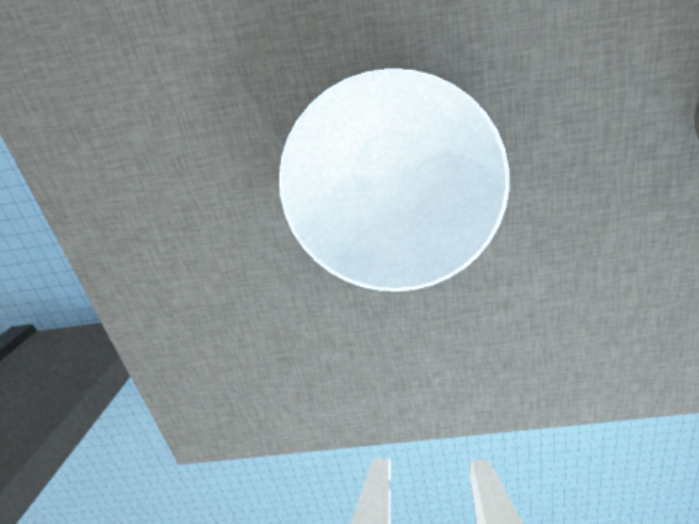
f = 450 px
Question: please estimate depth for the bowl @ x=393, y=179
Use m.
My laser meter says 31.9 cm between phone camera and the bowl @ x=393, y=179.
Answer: That's 0.319 metres.

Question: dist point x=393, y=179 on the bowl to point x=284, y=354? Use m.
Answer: I get 0.186 metres.

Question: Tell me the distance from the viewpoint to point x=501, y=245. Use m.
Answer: 0.337 metres.

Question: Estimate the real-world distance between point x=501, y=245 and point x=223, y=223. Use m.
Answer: Straight line: 0.213 metres.

